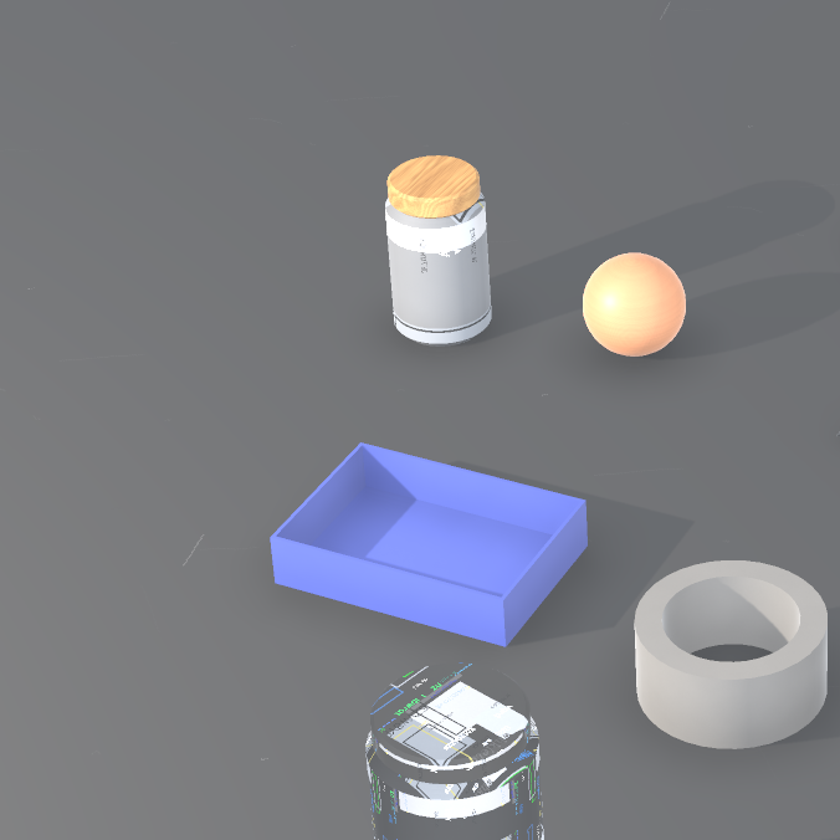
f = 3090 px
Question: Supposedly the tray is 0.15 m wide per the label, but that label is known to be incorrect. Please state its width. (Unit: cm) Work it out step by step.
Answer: Depth: about 179.7 cm
Opposite edges: (300, 506), (560, 577)
Span in pixels = sqrt((560 - 300)^2 + (577 - 506)^2) = 270 px
Physical span = depth * span in pixels / focal length = 179.7 * 270 / 3090 = 15.7 cm
